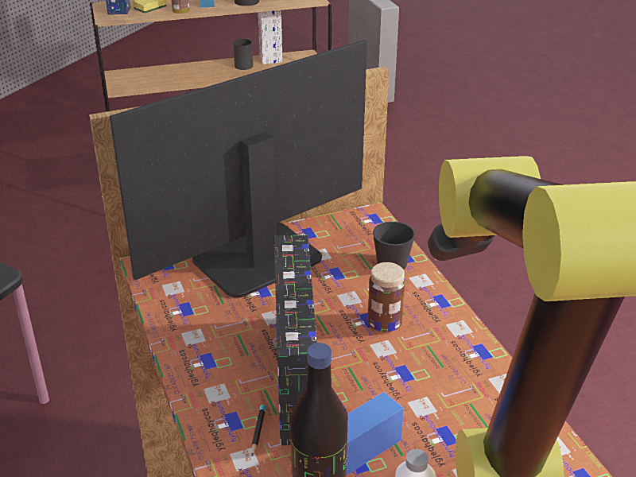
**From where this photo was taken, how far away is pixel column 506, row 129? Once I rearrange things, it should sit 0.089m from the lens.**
roughly 4.026m

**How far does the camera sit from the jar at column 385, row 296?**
roughly 1.538m

